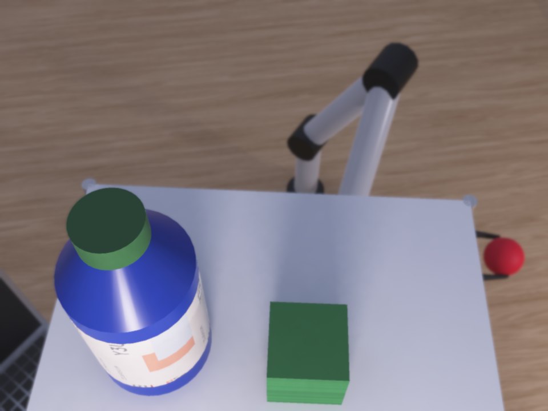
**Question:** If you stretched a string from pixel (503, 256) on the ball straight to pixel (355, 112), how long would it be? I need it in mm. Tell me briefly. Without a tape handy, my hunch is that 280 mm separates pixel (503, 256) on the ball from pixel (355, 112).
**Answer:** Straight-line distance, pixel (503, 256) on the ball to pixel (355, 112): 308 mm.

